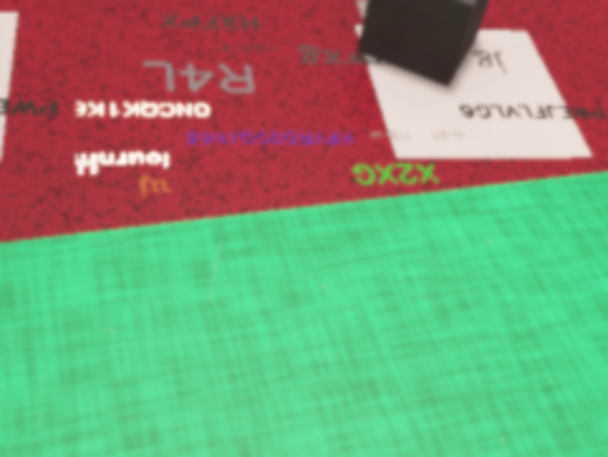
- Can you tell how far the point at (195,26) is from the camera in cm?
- The range from the camera to the point at (195,26) is 33.9 centimetres.
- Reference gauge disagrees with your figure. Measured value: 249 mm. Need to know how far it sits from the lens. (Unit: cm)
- The depth of the point at (195,26) is 24.9 centimetres.
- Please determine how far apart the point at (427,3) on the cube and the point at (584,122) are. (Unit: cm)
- Straight-line distance, the point at (427,3) on the cube to the point at (584,122): 5.7 centimetres.
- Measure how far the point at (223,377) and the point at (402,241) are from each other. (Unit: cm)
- Straight-line distance, the point at (223,377) to the point at (402,241): 5.5 centimetres.
